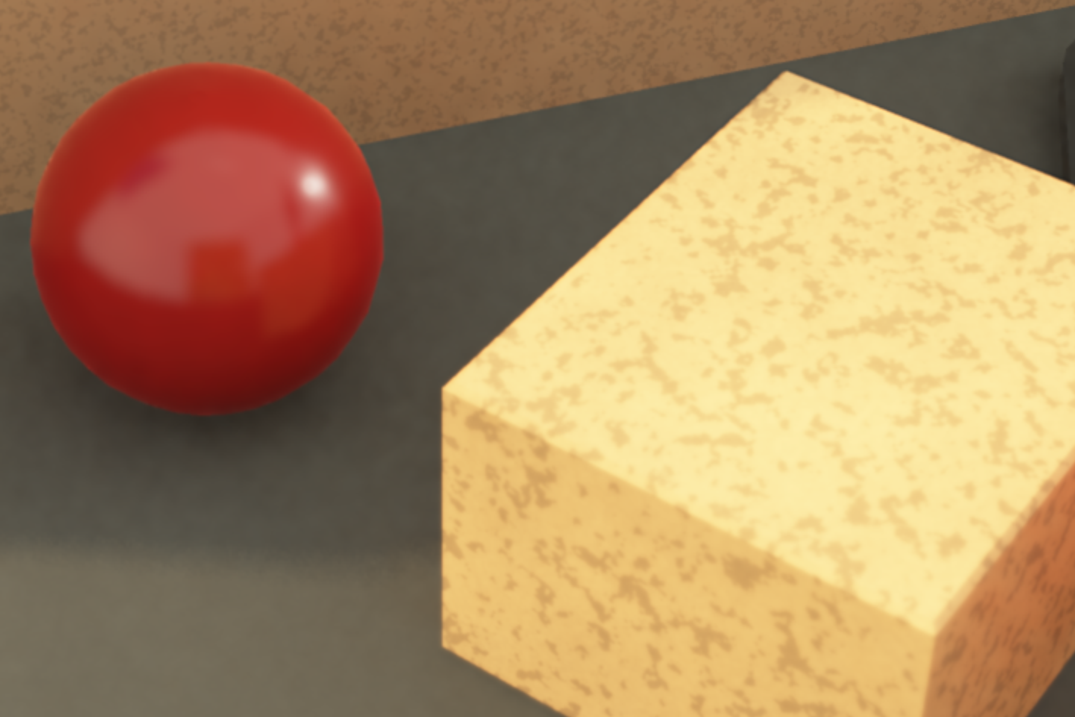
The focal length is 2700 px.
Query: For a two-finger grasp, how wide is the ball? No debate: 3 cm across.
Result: 3 cm.
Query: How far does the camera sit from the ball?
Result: Around 22.3 cm.
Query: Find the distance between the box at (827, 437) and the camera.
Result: Around 19.6 cm.
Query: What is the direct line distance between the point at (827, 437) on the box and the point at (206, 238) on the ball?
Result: Around 5.5 cm.
